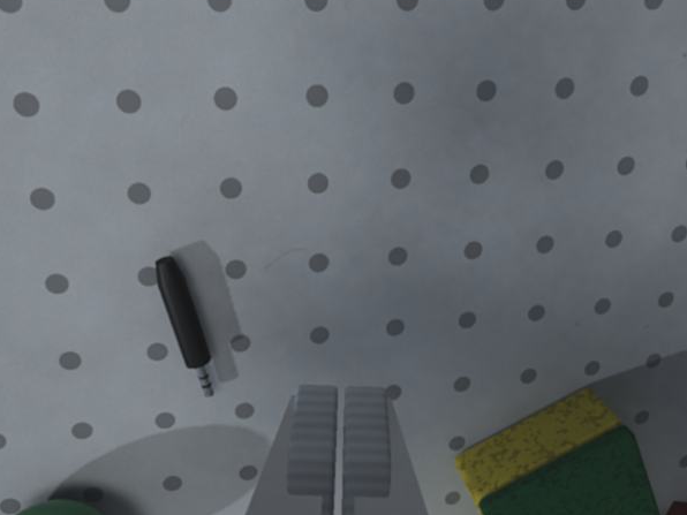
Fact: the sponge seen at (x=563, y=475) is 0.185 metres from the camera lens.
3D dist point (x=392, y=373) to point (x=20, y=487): 0.102 metres.
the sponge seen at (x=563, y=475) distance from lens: 0.185 metres.
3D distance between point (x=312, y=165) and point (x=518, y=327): 0.077 metres.
